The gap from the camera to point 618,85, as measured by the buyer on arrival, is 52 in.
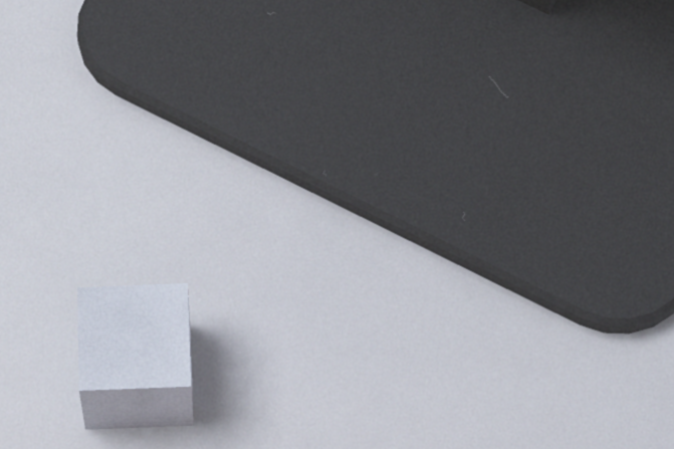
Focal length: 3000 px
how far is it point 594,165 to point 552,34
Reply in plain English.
Straight line: 2.6 in.
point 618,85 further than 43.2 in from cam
Yes.
